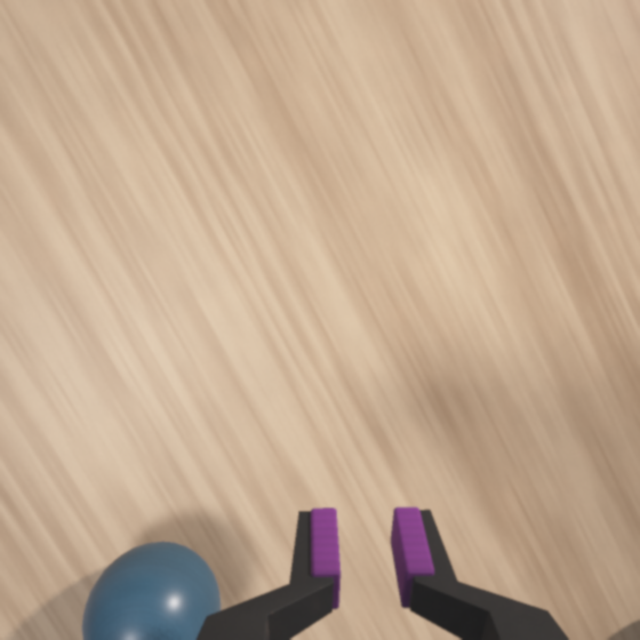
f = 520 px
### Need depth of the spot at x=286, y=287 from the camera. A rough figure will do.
10in

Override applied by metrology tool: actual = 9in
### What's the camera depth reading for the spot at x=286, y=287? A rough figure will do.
9in

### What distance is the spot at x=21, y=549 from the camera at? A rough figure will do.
9in

